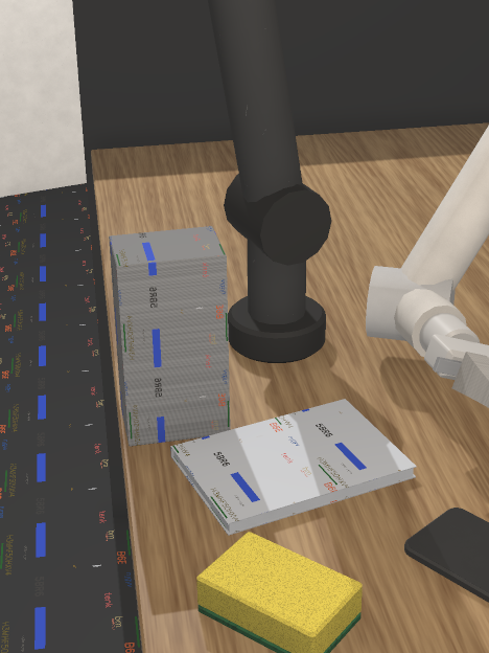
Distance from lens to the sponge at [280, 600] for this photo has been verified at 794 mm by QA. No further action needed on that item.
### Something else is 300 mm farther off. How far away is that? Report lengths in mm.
1094 mm.

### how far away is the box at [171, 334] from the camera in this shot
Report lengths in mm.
972 mm.

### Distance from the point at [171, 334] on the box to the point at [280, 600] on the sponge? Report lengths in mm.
270 mm.

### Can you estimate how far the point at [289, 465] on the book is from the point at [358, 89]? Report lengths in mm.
924 mm.

